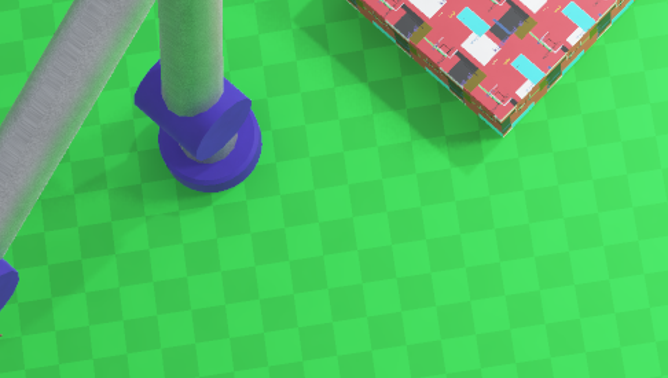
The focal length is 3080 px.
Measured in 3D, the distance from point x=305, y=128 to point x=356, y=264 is 15 cm.
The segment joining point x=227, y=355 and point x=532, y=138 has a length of 38 cm.
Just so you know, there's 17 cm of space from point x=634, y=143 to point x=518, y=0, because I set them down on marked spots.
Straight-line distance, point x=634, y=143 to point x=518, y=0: 17 cm.
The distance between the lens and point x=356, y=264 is 284 cm.
